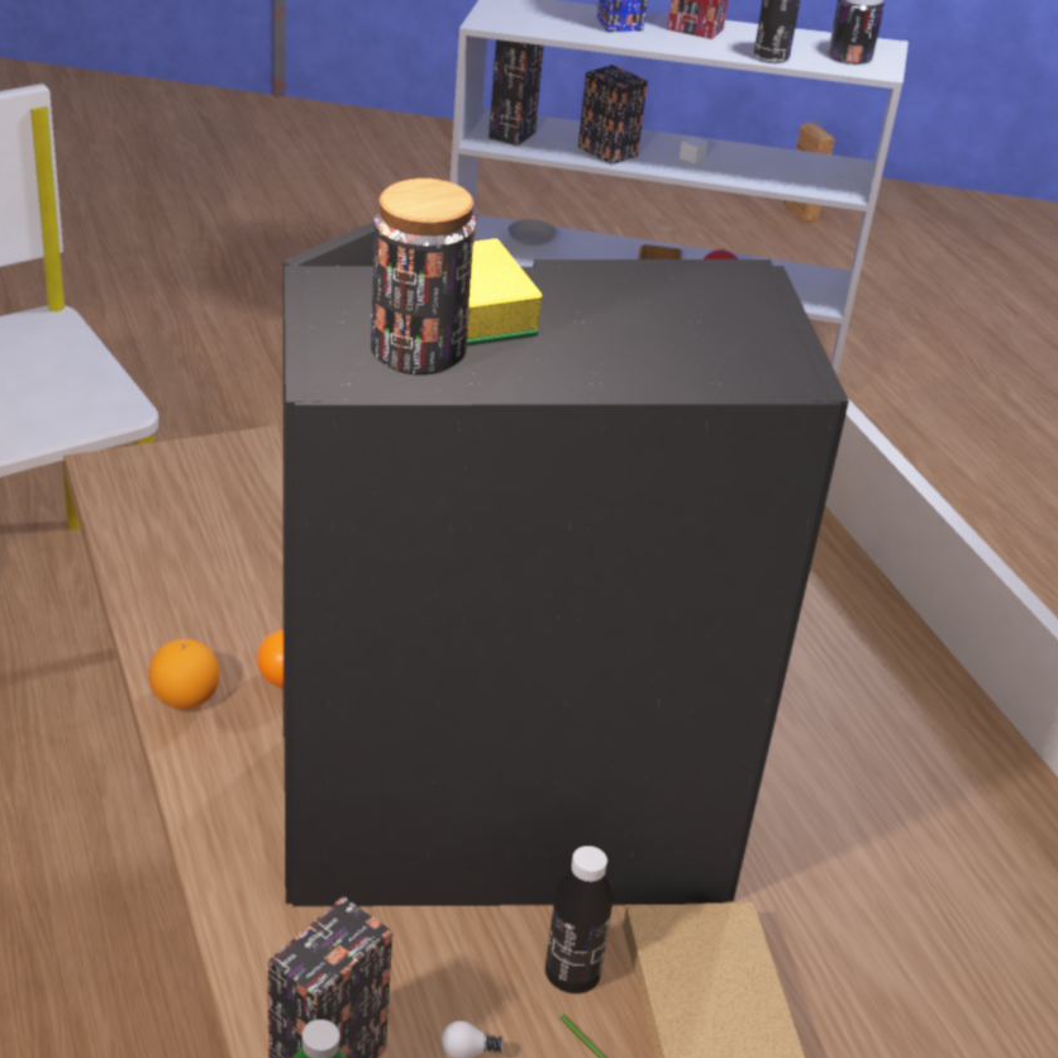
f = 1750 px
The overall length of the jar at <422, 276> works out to 15 cm.
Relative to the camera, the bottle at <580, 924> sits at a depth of 160 cm.
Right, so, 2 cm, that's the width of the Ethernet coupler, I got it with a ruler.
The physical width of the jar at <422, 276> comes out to 8 cm.
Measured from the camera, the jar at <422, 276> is 136 cm away.
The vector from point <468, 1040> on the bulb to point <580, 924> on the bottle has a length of 15 cm.
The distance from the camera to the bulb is 157 cm.
